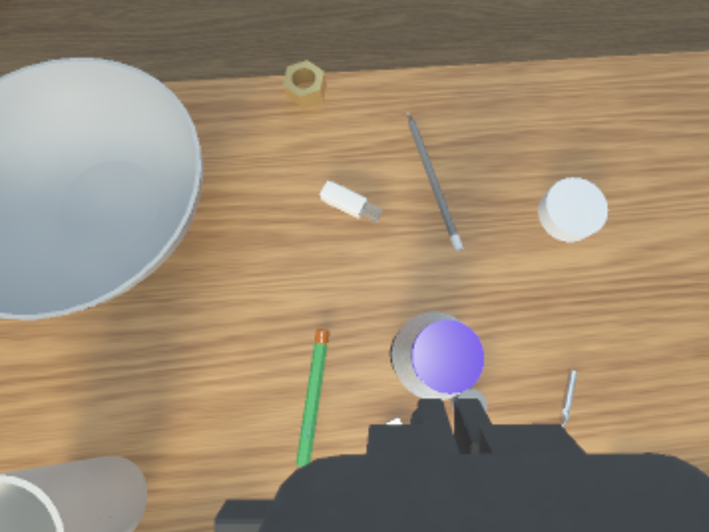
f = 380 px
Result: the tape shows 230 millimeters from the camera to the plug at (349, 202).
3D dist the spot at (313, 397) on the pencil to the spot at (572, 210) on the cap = 184 millimeters
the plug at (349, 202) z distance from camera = 230 millimeters
